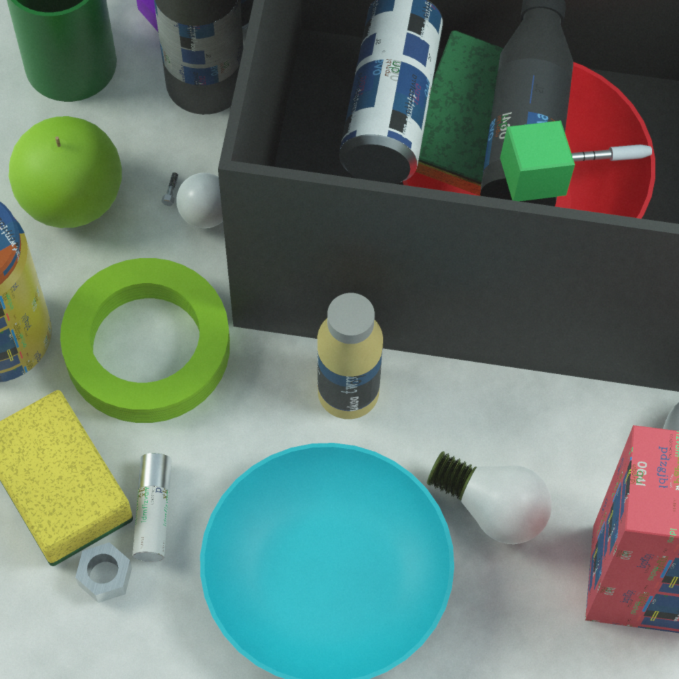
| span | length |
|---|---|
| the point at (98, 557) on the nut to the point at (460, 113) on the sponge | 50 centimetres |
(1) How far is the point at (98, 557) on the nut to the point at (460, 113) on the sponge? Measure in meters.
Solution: The stated value is 0.5 metres.
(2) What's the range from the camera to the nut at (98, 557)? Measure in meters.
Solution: The depth is 1.59 metres.
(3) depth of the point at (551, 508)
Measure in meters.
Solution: The depth is 1.58 metres.
